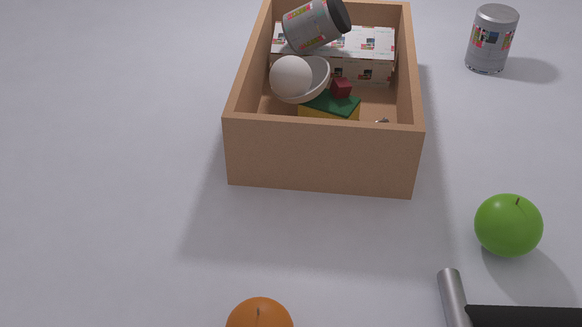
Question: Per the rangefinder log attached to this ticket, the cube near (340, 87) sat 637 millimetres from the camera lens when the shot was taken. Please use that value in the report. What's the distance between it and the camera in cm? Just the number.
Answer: 63.7

